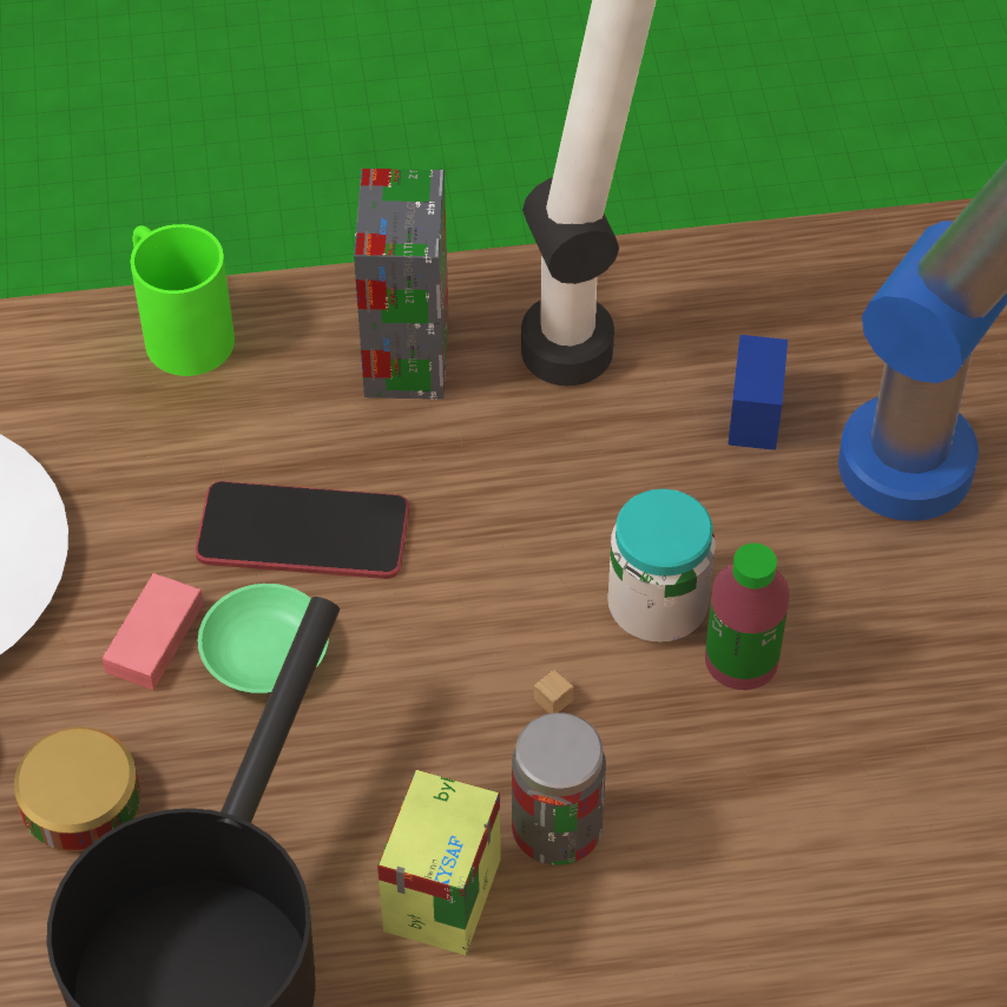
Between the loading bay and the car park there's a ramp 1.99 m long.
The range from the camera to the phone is 1.92 m.
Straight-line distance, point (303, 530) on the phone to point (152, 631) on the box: 0.15 m.
